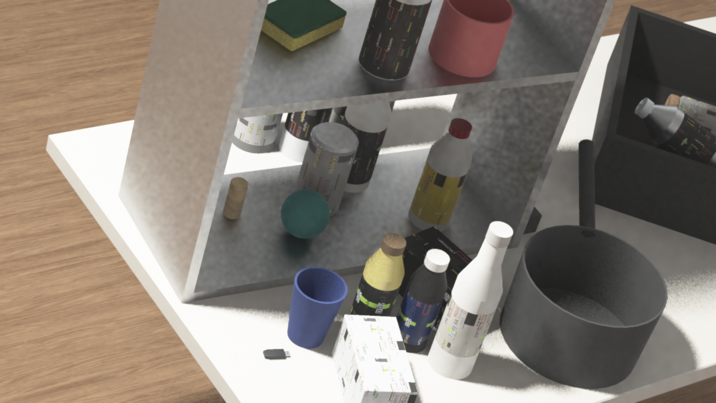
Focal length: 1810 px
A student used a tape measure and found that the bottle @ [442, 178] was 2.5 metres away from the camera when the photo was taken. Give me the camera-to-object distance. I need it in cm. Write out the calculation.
Depth = 250.0 cm (your figure)
There's nothing to calculate: the depth is 250.0 cm.
